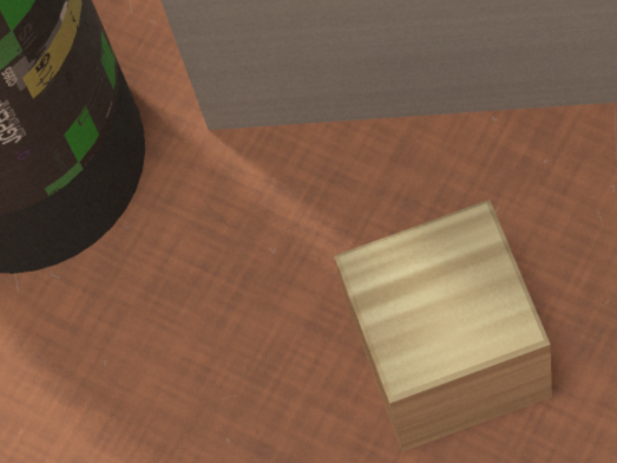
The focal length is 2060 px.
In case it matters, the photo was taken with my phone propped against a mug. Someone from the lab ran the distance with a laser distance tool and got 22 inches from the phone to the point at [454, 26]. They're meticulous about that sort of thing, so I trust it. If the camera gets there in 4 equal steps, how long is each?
That comes to 5.5 inches.

